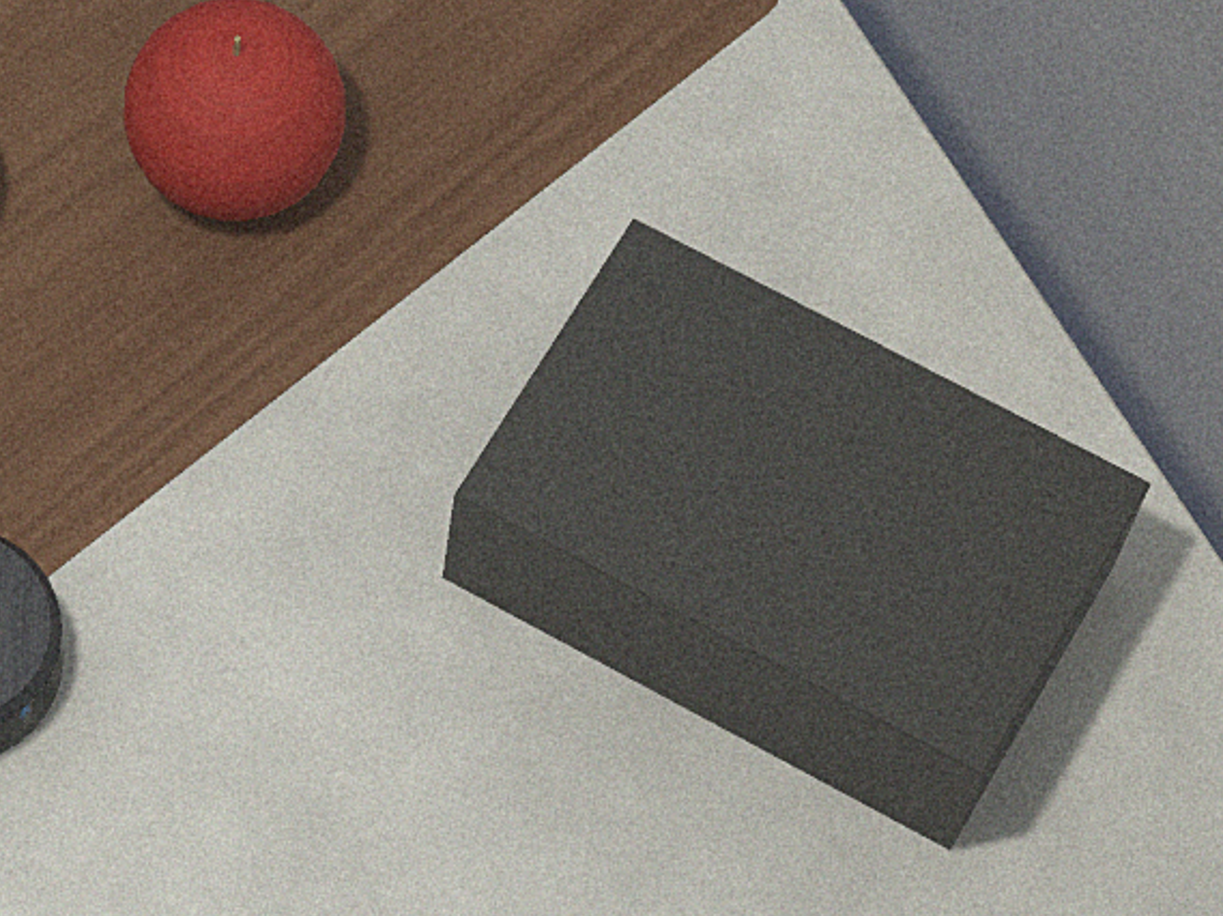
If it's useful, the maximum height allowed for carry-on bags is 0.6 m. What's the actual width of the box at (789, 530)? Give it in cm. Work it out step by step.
Distance: about 163.9 cm
Edges: (688, 708), (883, 346)
Size in pixels = sqrt((883 - 688)^2 + (708 - 346)^2) = 411 px
Focal length: about 4530 px
Actual size = distance * size in pixels / focal length = 163.9 * 411 / 4530 = 14.9 cm
